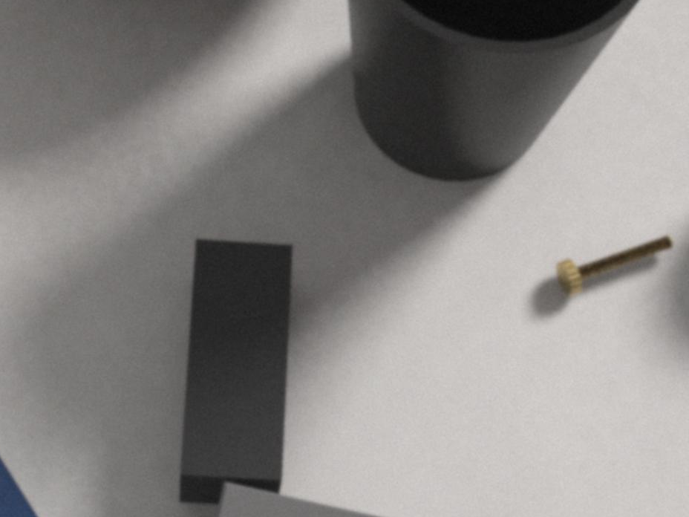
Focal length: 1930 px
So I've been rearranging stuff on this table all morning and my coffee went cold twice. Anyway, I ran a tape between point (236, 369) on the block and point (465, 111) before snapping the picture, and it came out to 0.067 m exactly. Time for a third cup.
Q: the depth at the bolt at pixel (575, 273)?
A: approximately 0.403 m
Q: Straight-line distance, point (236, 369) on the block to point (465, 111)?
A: 0.067 m
